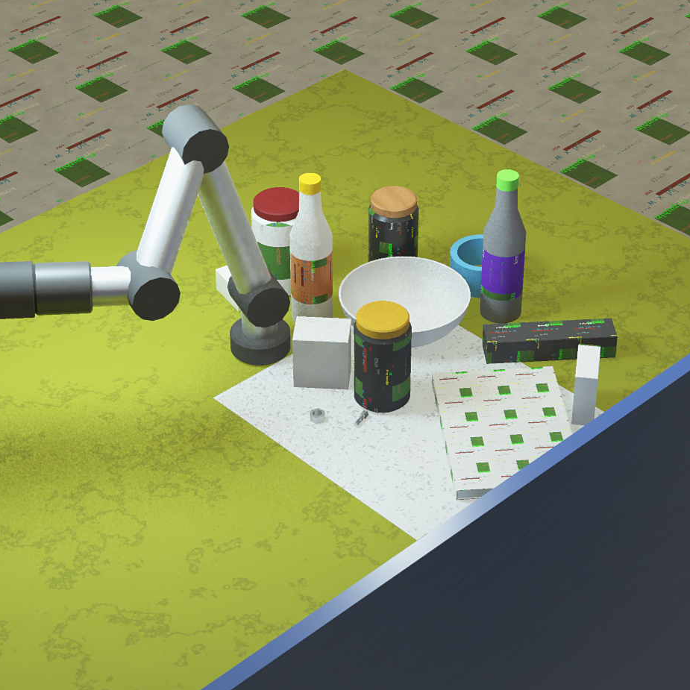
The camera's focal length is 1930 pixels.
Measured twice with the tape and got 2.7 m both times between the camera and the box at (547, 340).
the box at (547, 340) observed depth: 2.7 m
